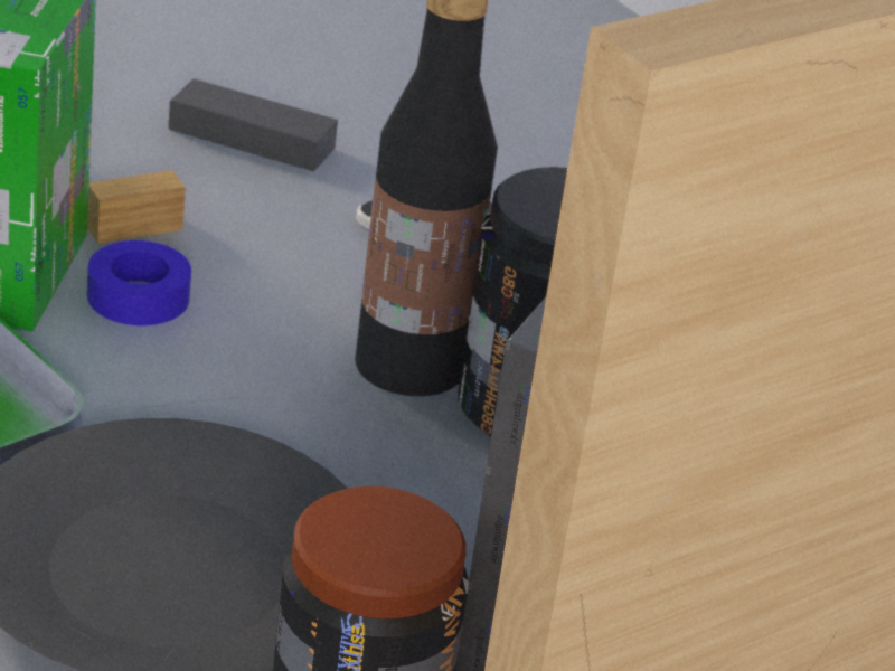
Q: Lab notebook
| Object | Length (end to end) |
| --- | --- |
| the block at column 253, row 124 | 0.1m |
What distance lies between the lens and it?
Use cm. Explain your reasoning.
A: Physical size ≈ 10.0 cm (from the question)
Opposite edges: (170, 101), (334, 148)
Apparent size = √((334 - 170)² + (148 - 101)²) = 171 px
Focal length ≈ 2410 px
Distance = focal length × physical size / apparent size = 2410 × 10.0 / 171 = 140.9 cm
